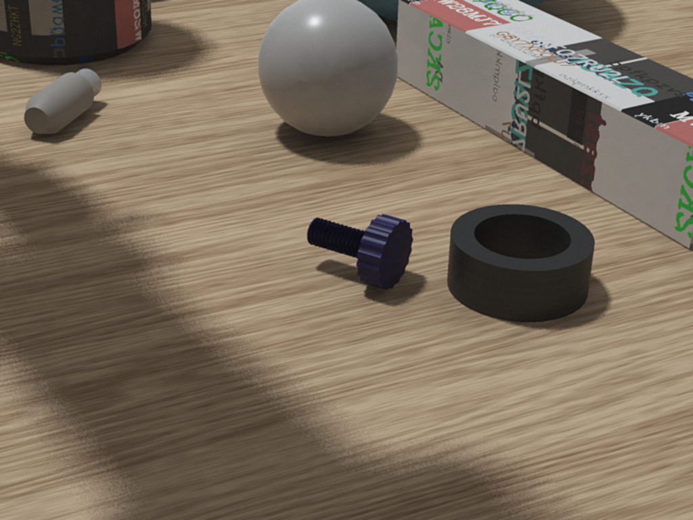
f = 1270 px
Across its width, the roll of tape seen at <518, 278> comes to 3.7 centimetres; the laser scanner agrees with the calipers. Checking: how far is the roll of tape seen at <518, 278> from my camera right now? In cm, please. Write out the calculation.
Physical size = 3.7 cm (from the question)
Edges: (449, 254), (590, 271)
Apparent size = √((590 − 449)² + (271 − 254)²) = 142 px
Distance from the camera = focal length × physical size ÷ apparent size = 1270 × 3.7 ÷ 142 = 33.1 cm
